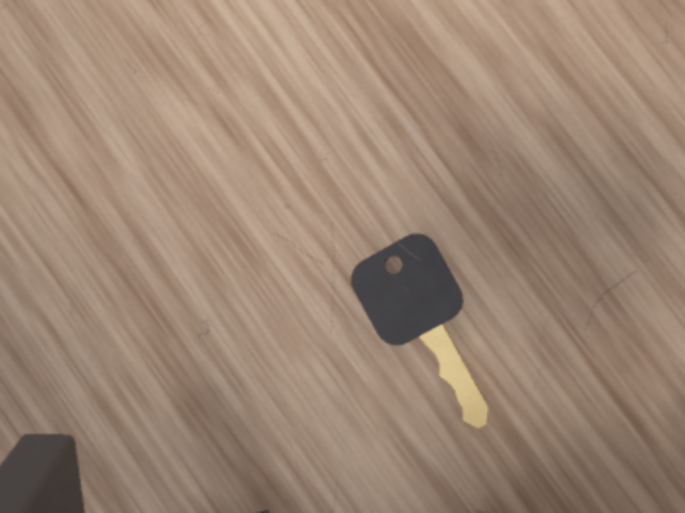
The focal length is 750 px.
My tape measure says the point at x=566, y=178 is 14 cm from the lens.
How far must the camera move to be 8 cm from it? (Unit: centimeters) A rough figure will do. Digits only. 6
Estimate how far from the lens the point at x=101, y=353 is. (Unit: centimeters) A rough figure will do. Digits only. 15
